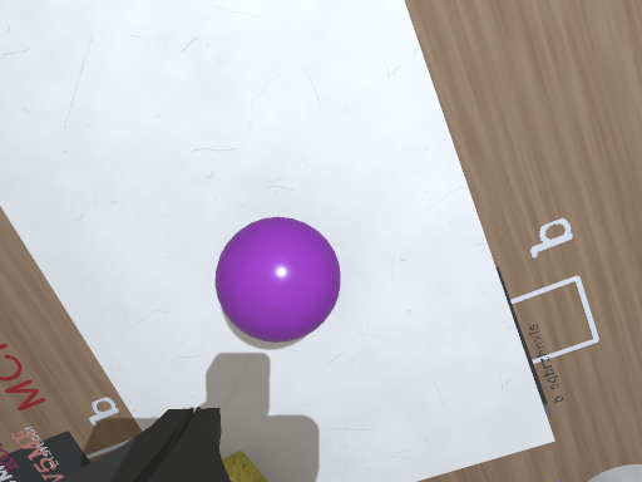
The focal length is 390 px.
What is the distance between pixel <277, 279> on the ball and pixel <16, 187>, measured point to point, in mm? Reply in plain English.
The segment joining pixel <277, 279> on the ball and pixel <16, 187> has a length of 186mm.
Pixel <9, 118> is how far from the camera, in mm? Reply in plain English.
The distance from the camera to pixel <9, 118> is 230mm.
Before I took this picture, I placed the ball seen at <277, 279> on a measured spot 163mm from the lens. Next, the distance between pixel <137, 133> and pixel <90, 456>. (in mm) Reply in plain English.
Measured point to point, pixel <137, 133> and pixel <90, 456> are 224mm apart.
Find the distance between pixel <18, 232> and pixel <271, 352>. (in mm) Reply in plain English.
Pixel <18, 232> and pixel <271, 352> are 164mm apart.
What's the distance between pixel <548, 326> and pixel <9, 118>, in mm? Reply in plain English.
The 3D distance between pixel <548, 326> and pixel <9, 118> comes to 323mm.
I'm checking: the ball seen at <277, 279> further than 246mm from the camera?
No
